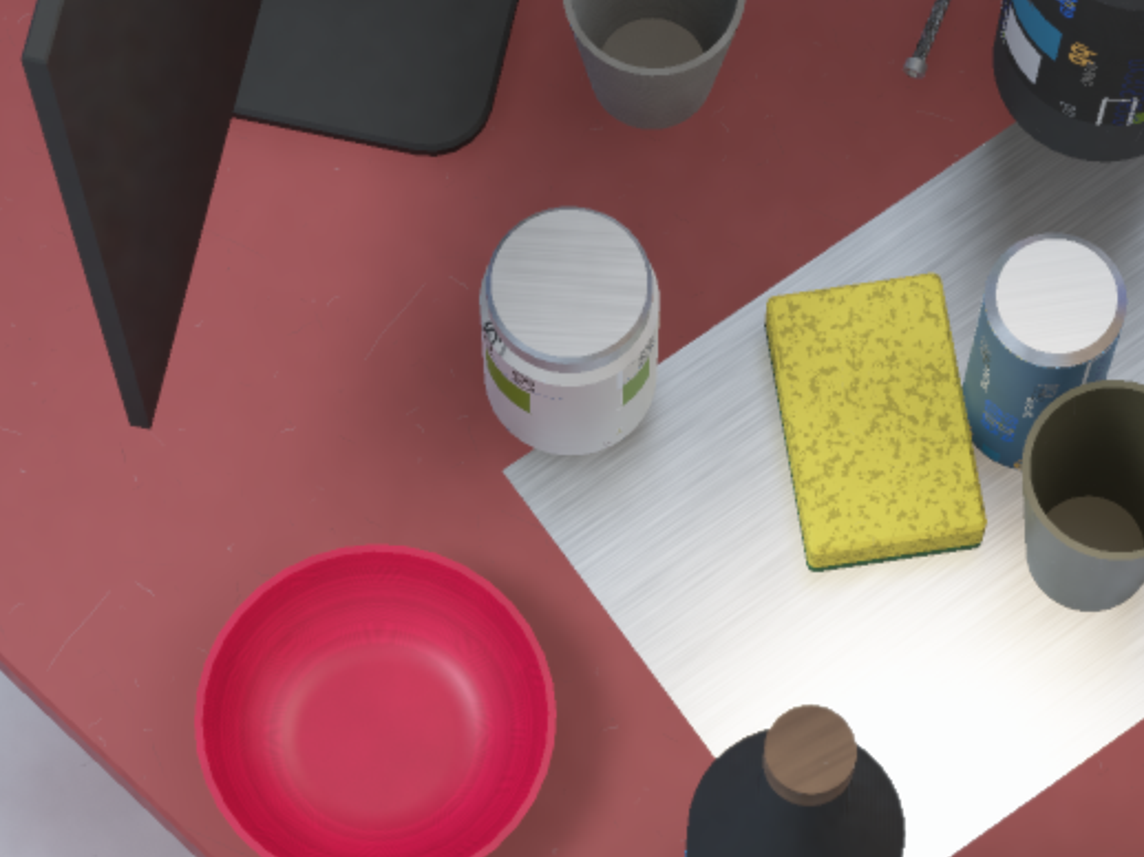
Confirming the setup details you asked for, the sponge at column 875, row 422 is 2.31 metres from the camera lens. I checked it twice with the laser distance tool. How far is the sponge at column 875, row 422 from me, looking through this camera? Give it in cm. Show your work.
Distance ≈ 231.0 cm, as given
No estimate is needed, so the answer is 231.0 cm.
